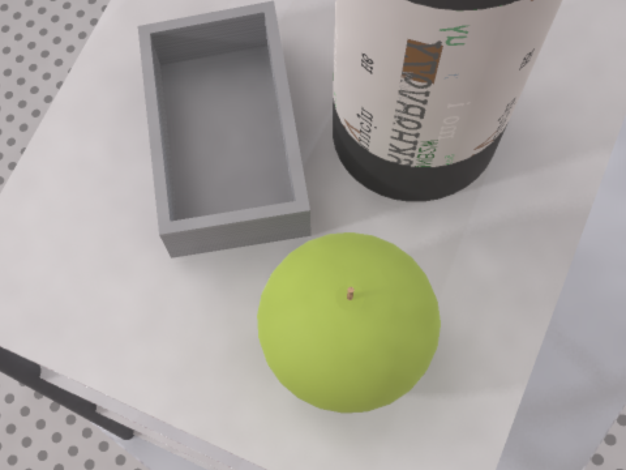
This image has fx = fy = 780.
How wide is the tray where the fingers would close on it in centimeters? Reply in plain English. I'd estimate 7.4 cm.
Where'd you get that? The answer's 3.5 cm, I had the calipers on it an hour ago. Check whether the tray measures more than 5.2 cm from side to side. no
